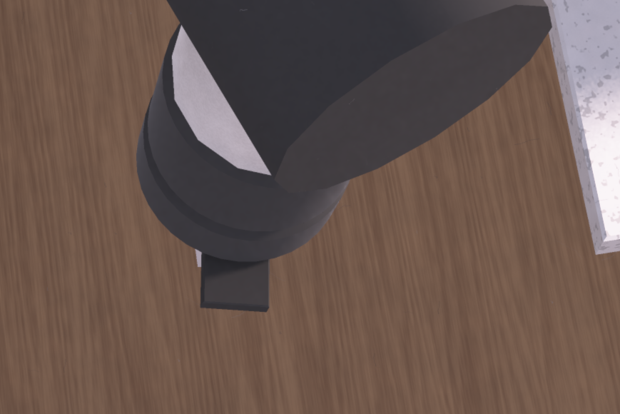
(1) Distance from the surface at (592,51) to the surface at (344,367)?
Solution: About 83.1 centimeters
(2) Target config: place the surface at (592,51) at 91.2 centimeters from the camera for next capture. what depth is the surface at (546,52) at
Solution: About 181.3 centimeters
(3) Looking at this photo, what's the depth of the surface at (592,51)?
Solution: About 93.4 centimeters
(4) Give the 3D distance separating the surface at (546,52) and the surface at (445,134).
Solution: About 13.9 centimeters
